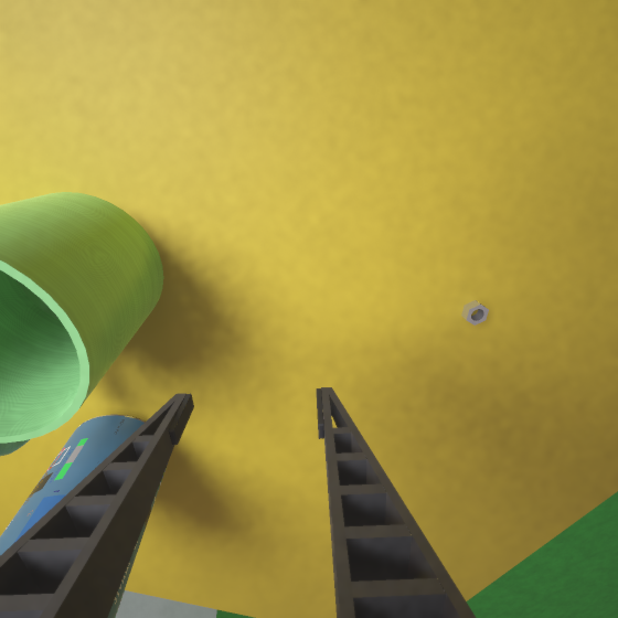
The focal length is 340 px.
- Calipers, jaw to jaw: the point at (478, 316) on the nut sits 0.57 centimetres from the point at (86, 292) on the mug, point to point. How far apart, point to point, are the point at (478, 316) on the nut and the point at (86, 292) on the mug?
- I think there's been a mix-up: it looks like 21 centimetres, not 0.57 centimetres.
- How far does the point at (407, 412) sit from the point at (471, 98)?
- approximately 20 centimetres
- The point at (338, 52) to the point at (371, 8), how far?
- approximately 2 centimetres
